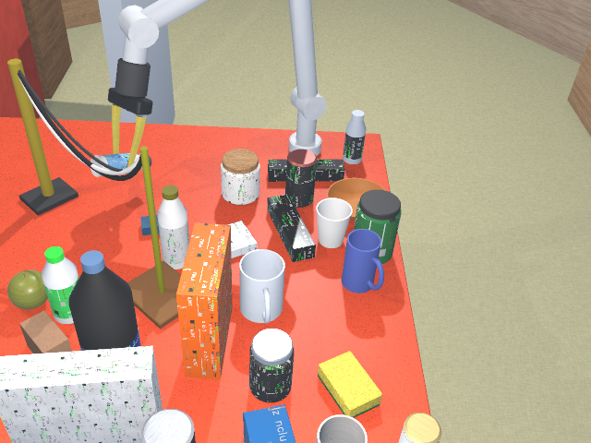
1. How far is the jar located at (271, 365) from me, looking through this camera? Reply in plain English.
The jar located at (271, 365) is at a depth of 998 millimeters.
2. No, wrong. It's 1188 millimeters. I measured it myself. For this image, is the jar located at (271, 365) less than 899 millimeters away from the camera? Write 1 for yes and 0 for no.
0
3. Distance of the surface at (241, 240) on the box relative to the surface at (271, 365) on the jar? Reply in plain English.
Going straight from the surface at (271, 365) on the jar to the surface at (241, 240) on the box covers 462 millimeters.
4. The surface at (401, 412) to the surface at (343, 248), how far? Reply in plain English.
The Euclidean distance from the surface at (401, 412) to the surface at (343, 248) measures 477 millimeters.
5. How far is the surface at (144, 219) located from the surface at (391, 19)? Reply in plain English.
The direct distance between the surface at (144, 219) and the surface at (391, 19) works out to 3490 millimeters.
